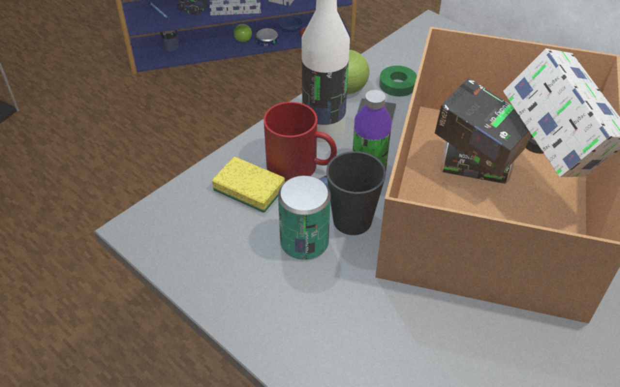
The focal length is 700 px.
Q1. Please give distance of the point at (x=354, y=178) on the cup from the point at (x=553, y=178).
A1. about 34.3 cm

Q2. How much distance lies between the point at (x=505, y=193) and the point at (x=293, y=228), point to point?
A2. about 37 cm

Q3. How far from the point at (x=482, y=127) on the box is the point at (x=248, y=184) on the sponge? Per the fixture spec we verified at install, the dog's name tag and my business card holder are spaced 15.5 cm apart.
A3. about 37 cm

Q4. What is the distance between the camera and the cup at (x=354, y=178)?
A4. about 106.7 cm

